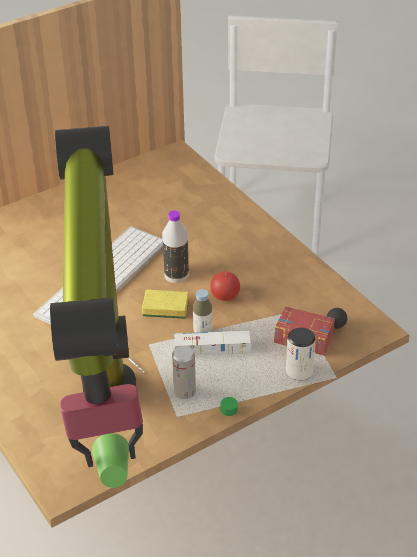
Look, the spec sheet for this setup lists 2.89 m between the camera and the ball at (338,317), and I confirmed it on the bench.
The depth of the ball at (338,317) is 2.89 m.
